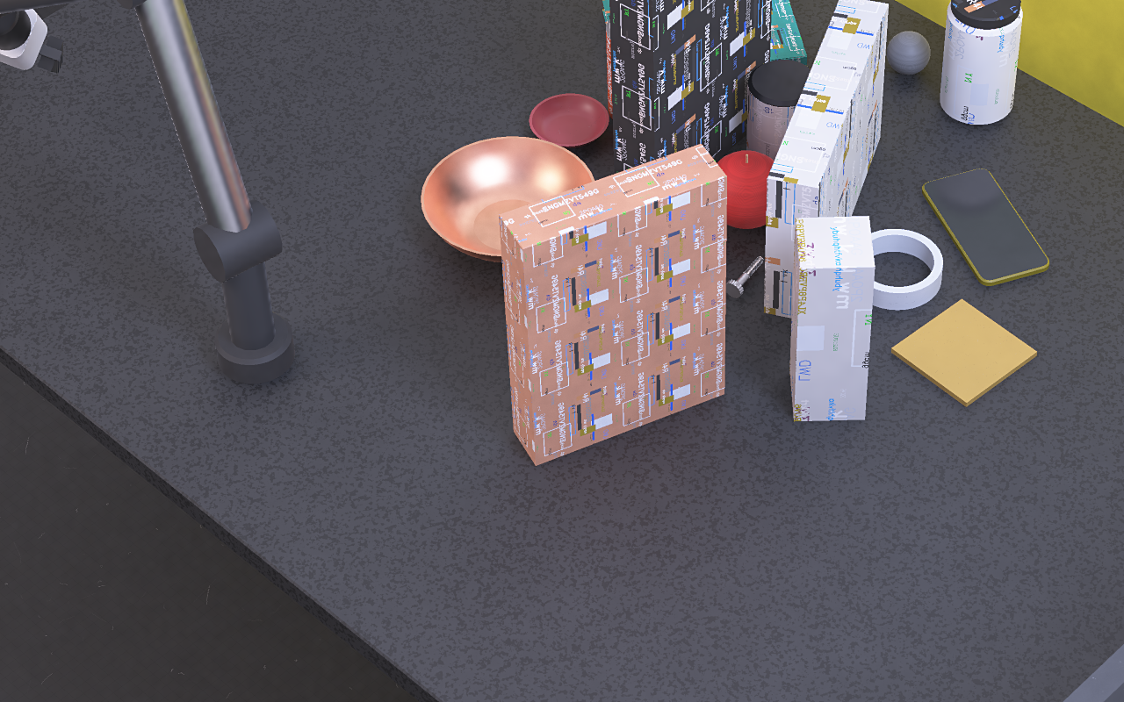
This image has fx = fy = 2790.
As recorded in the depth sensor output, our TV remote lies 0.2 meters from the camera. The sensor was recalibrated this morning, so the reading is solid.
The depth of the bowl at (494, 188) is 2.94 meters.
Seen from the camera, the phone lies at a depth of 2.87 meters.
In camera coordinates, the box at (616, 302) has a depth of 2.57 meters.
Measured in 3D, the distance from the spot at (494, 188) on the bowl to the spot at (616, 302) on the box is 0.41 meters.
